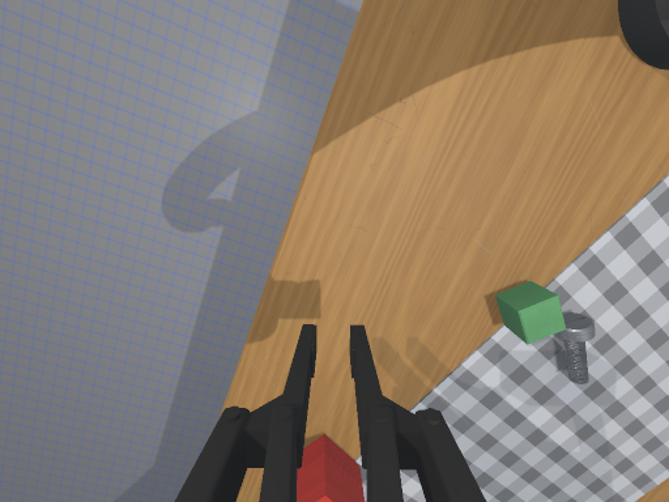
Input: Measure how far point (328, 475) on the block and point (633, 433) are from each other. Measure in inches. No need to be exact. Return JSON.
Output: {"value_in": 10}
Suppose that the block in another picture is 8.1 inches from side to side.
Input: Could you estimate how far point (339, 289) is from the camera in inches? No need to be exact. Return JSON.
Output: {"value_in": 8}
